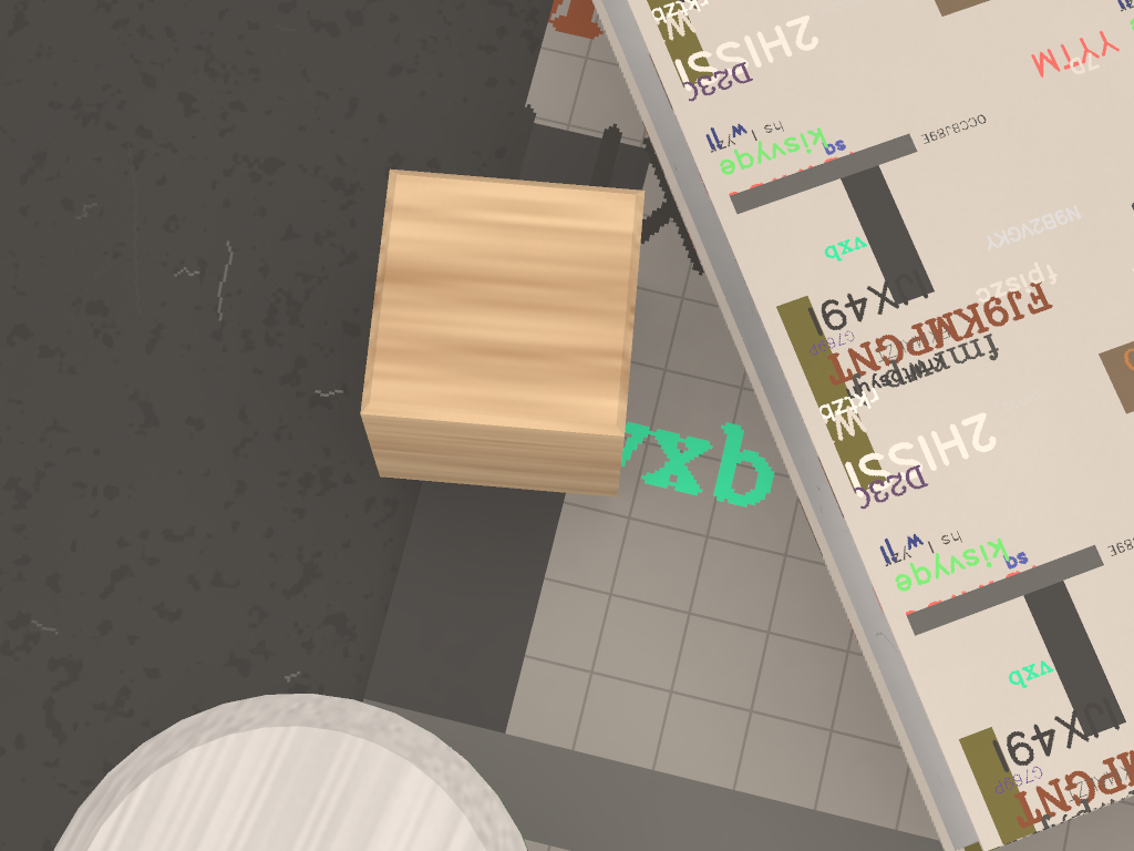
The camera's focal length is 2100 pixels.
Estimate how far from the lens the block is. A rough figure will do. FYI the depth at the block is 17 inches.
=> 17 inches
